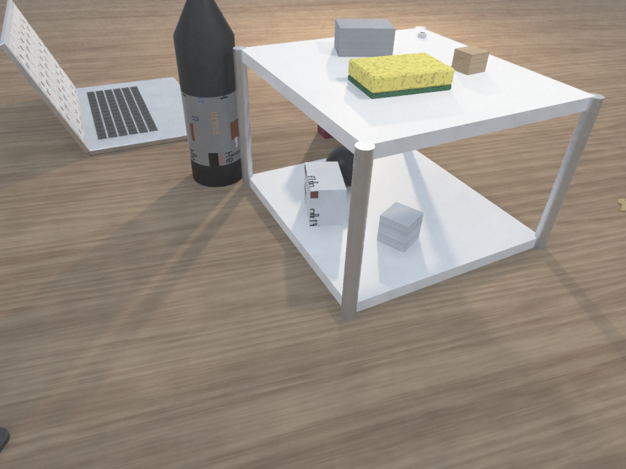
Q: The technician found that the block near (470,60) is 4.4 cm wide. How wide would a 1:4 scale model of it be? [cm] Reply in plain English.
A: That would be 1.1 cm.
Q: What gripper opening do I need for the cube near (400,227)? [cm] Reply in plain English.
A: 6.2 cm
